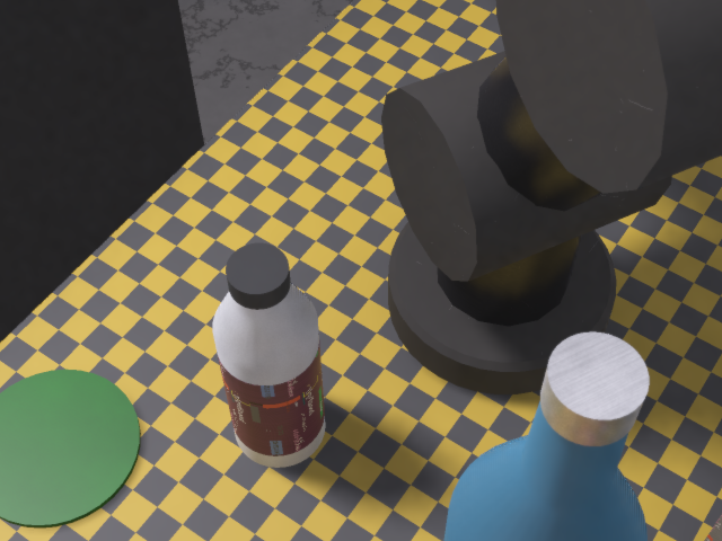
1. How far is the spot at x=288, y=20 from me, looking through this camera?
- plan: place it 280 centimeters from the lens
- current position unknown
Roughly 207.1 centimeters.
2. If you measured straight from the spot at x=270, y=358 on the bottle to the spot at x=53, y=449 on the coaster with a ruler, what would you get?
Approximately 17.6 centimeters.
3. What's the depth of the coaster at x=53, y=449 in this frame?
Around 64 centimeters.
